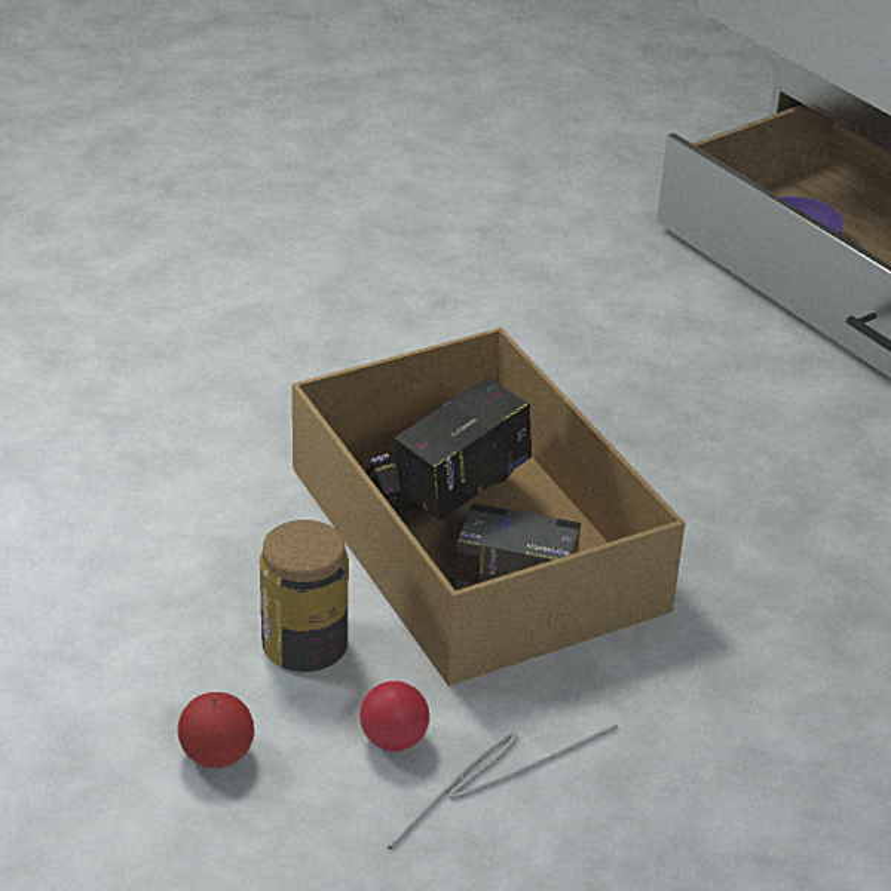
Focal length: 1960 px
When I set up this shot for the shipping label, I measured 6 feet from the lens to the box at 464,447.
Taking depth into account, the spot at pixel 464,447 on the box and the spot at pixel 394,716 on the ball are 1 foot apart.
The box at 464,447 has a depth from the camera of 6 feet.
